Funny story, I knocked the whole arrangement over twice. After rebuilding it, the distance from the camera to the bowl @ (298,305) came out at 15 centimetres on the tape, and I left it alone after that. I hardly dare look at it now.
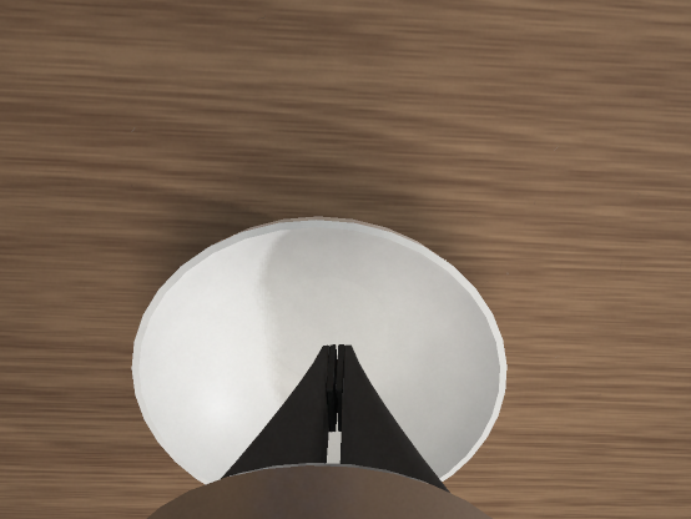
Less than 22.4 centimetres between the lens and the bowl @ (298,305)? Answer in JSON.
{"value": true}
